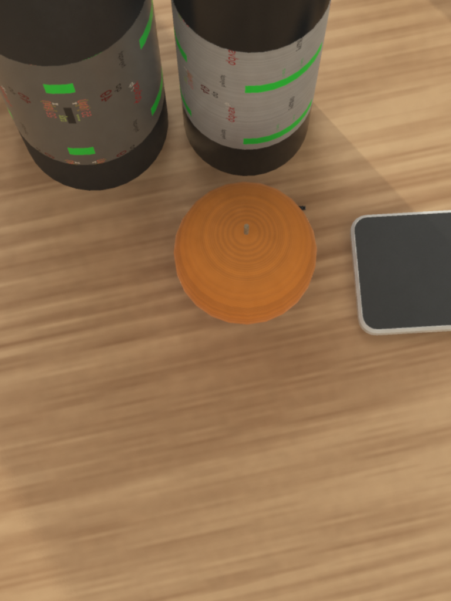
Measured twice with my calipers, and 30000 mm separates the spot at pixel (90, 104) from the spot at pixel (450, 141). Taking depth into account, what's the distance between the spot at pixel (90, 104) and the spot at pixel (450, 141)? That 30000 mm doesn't fit this picture. I'd estimate 232 mm.
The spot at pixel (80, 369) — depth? 575 mm
